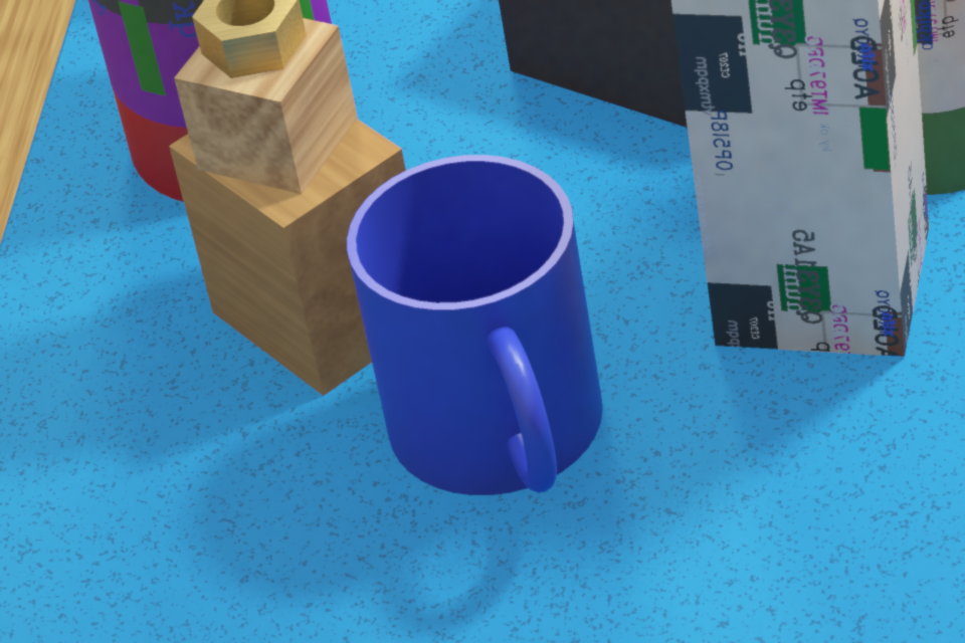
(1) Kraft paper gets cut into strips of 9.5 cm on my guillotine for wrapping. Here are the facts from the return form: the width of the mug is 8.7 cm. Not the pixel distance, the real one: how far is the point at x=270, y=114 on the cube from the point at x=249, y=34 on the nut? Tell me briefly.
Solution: 3.2 cm
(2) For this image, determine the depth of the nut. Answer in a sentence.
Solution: It's 137.6 cm away.
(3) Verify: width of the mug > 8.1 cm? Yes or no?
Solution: Yes.
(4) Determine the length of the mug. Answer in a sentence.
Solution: It's 13.6 cm long.
